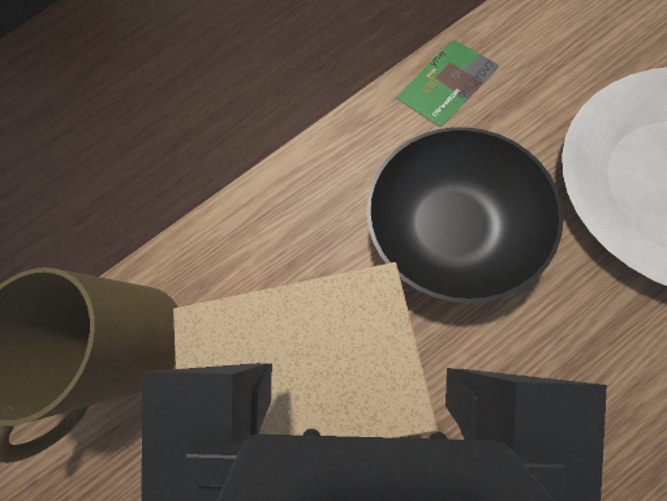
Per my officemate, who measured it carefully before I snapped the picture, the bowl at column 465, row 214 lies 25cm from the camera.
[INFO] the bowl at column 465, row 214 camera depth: 25cm
